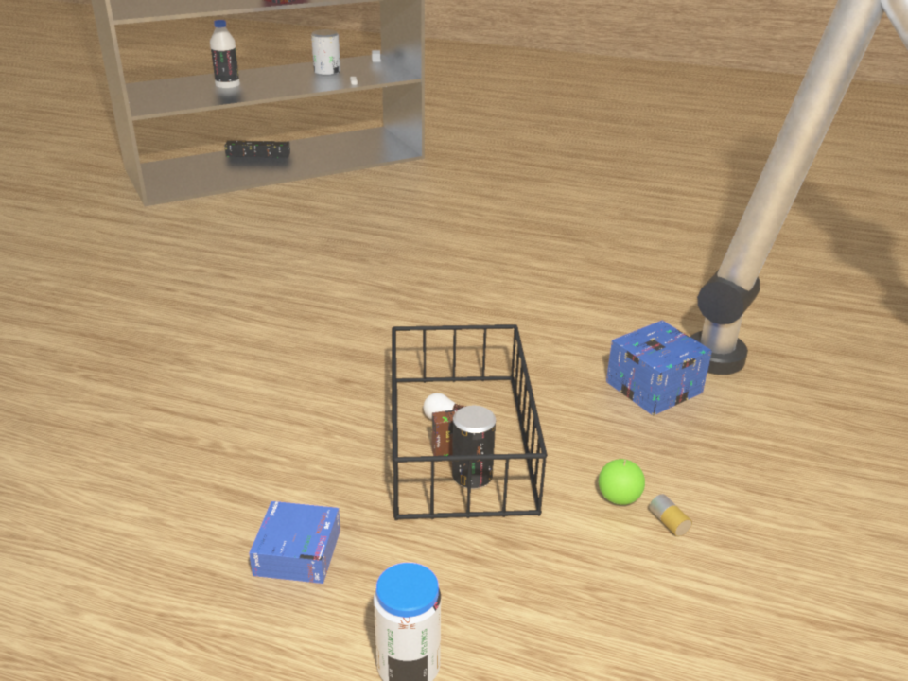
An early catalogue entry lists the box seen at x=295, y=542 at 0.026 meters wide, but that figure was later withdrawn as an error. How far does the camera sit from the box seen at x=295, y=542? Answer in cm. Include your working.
Actual size ≈ 11.2 cm
Edges: (255, 537), (335, 546)
Size in pixels = √((335 - 255)² + (546 - 537)²) = 81 px
Focal length ≈ 870 px
Distance from the camera = focal length · actual size / size in pixels = 870 · 11.2 / 81 = 120.3 cm
